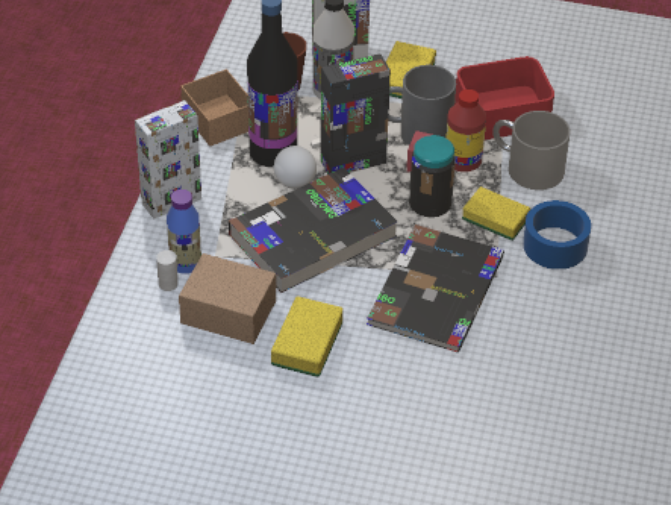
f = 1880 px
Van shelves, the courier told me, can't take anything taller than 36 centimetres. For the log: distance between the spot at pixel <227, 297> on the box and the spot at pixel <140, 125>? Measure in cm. ~29 centimetres
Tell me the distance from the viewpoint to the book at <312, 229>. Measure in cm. ~279 centimetres
